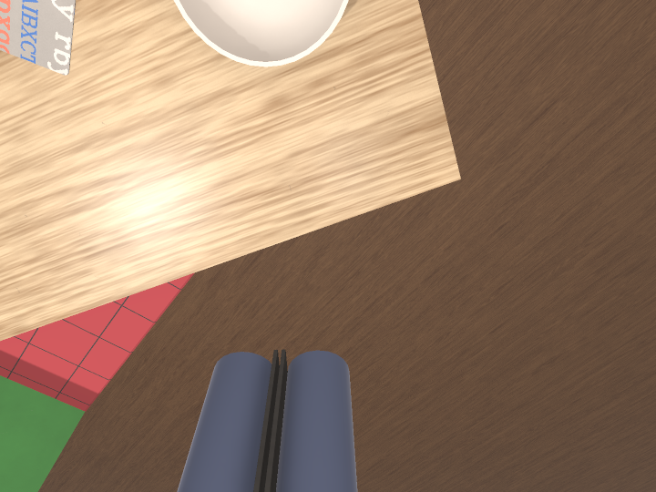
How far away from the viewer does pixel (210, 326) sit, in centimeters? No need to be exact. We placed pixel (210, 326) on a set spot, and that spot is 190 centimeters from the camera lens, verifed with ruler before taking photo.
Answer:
190
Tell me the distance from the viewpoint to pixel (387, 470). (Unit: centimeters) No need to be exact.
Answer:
249
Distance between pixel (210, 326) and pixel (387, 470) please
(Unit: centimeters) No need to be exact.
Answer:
147
